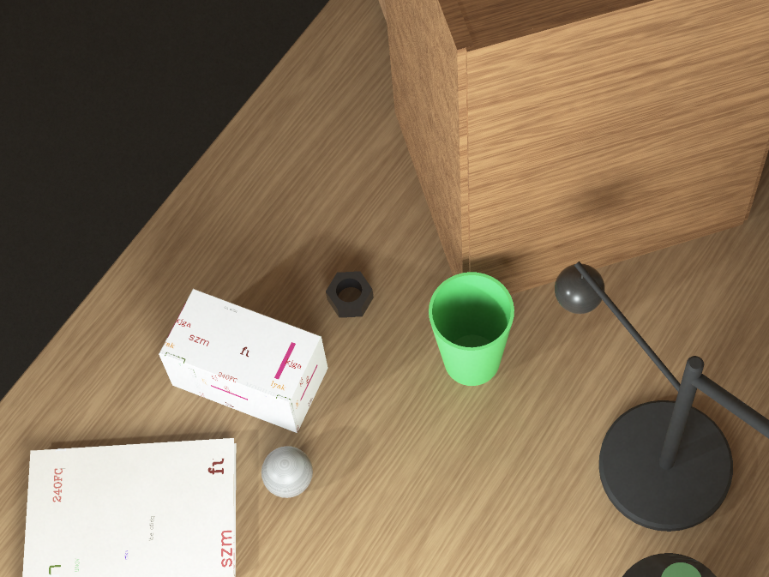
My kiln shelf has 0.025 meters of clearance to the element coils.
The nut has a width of 0.04 meters.
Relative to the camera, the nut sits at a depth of 1.64 meters.
